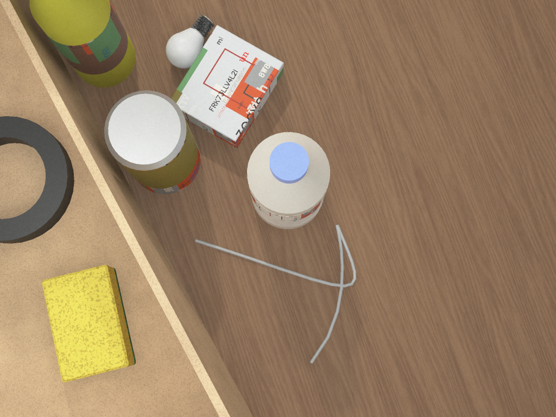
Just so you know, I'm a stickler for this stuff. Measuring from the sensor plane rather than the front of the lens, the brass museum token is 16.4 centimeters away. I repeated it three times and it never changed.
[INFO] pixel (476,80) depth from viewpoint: 76.6 centimeters.
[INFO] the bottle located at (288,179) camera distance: 60.2 centimeters.
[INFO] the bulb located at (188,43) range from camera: 73.8 centimeters.
